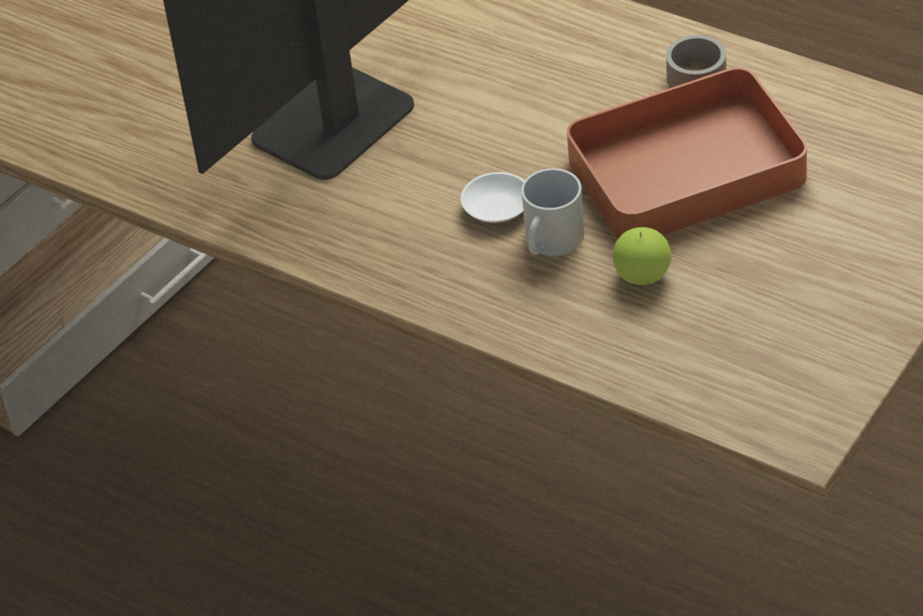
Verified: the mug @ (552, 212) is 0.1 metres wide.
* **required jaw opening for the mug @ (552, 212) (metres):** 0.1
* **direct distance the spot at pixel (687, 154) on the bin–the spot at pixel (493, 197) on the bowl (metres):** 0.36
